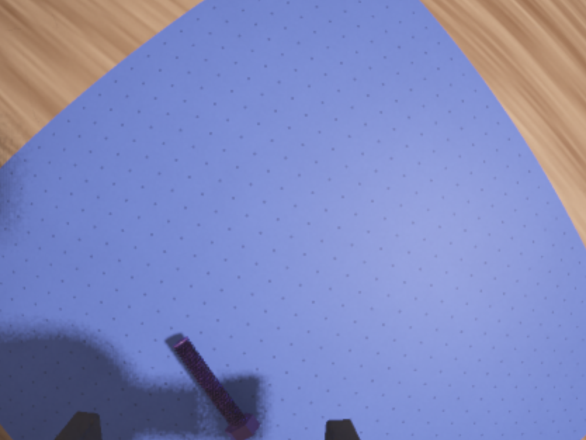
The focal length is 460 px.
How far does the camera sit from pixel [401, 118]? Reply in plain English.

The camera sees pixel [401, 118] at a depth of 7.4 inches.

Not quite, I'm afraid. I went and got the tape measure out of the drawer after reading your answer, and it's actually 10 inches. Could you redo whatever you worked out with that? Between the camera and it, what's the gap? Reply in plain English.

Pixel [401, 118] has a depth from the camera of 10 inches.

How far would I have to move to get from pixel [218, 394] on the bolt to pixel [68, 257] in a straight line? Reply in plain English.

Between pixel [218, 394] on the bolt and pixel [68, 257], the distance is 4.6 inches.

